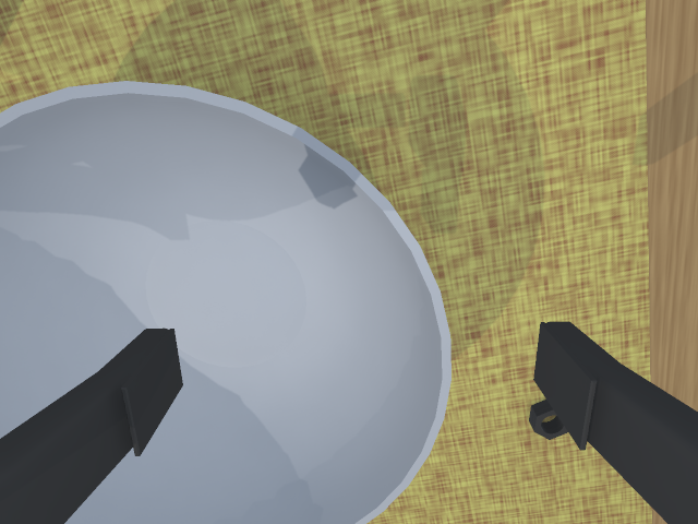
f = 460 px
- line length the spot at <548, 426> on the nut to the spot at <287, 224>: 16.2 cm
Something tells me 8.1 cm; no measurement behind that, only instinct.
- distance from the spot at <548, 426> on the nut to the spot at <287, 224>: 16.2 cm
